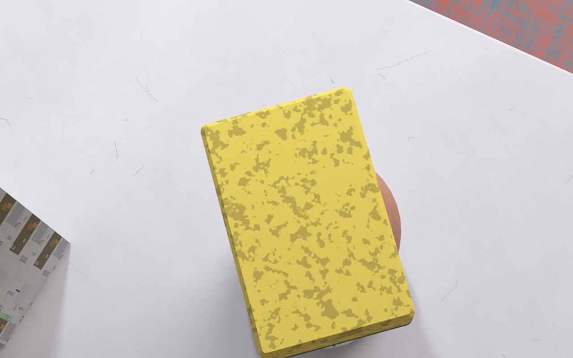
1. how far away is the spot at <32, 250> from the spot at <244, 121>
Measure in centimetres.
16.8
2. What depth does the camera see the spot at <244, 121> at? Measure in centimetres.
61.2
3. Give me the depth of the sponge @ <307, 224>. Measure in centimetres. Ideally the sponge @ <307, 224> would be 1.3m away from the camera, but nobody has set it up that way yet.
60.1
